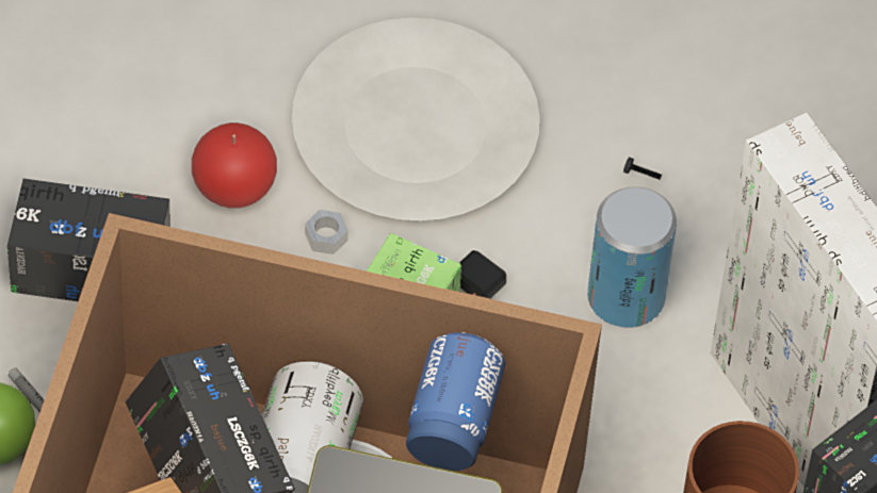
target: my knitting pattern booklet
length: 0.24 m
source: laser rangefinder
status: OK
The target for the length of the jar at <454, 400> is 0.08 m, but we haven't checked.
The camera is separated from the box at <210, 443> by 3.36 m.
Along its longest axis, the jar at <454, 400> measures 0.11 m.
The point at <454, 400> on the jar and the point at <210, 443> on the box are 0.19 m apart.
